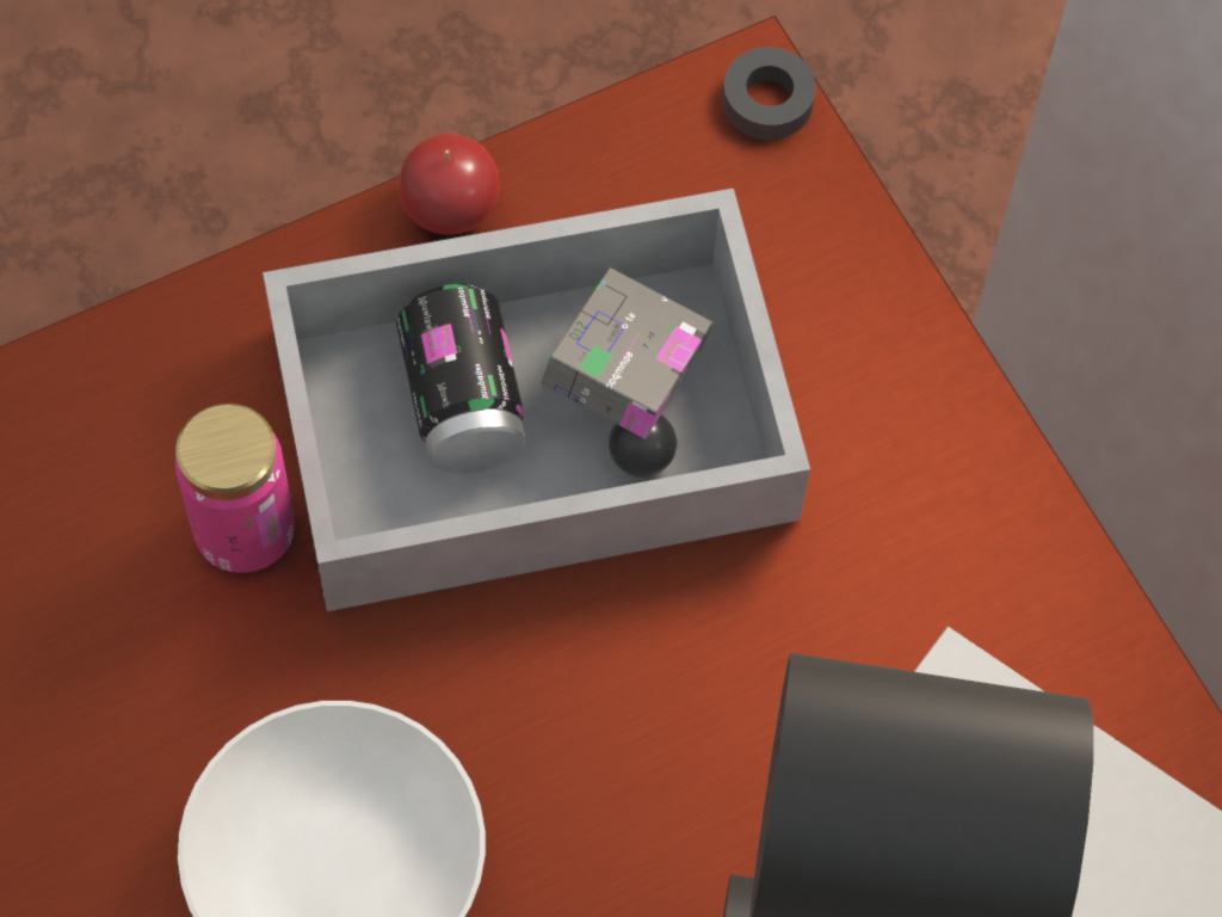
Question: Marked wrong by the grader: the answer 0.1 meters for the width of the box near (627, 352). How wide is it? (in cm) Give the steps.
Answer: Distance ≈ 174.6 cm
Endpoints: (573, 323), (680, 381)
Size in pixels = √((680 − 573)² + (381 − 323)²) = 122 px
Focal length ≈ 2840 px
Real size = distance × size in pixels / focal length = 174.6 × 122 / 2840 = 7.5 cm
